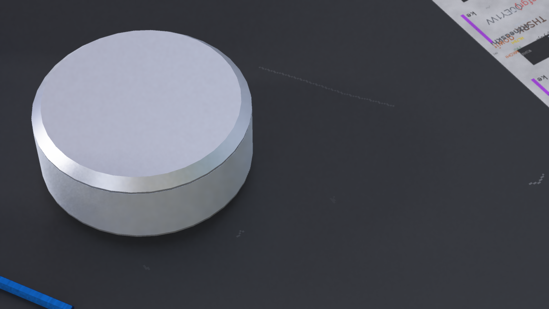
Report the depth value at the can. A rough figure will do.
about 18 inches
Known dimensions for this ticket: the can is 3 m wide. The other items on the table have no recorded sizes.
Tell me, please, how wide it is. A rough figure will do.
About 3 inches, going by the photo. Is 3 m a typo?
